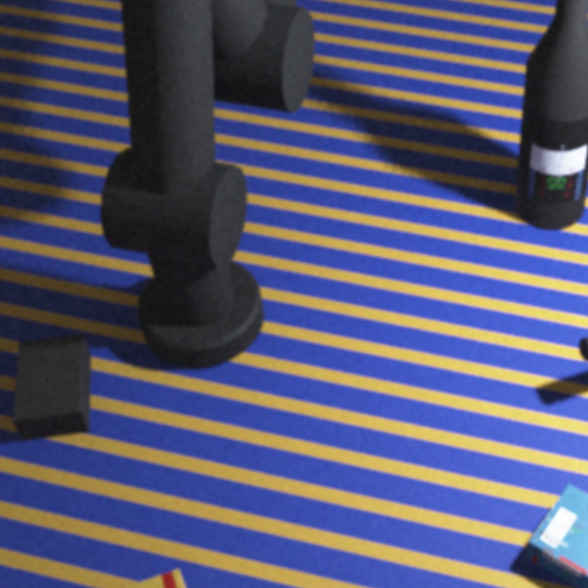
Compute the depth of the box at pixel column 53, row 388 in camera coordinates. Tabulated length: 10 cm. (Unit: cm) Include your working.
Actual span ≈ 10.0 cm, as given
Endpoints: (52, 339), (52, 436)
Span in the image = 436 - 339 = 97 px
Focal length ≈ 1120 px
Distance = focal length * actual span / span in the image = 1120 * 10.0 / 97 = 115.5 cm
